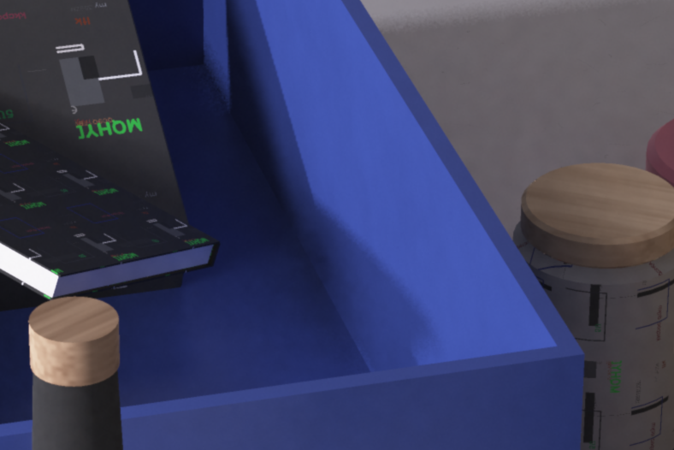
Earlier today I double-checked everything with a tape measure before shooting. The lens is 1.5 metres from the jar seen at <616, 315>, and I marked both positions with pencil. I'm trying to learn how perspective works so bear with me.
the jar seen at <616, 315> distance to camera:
1.5 metres
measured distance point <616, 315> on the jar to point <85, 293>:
0.2 metres
